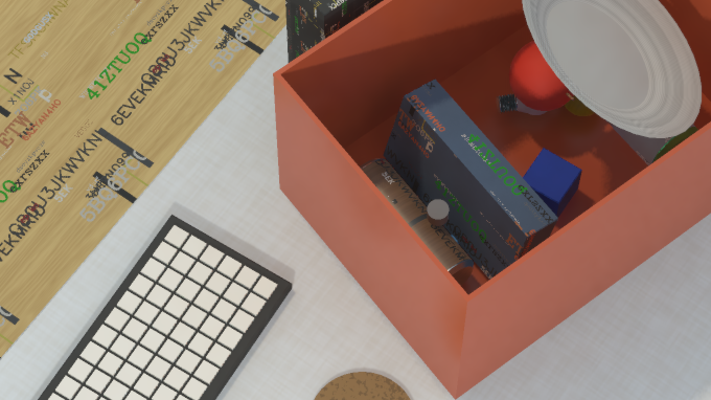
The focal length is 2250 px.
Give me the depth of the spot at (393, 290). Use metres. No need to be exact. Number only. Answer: 2
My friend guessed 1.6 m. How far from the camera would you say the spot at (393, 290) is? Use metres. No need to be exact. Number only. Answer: 2
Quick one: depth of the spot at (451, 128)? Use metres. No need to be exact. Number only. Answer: 2
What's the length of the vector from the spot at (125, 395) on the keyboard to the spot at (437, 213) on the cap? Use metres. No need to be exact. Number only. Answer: 0.3
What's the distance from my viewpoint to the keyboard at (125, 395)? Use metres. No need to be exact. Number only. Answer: 2
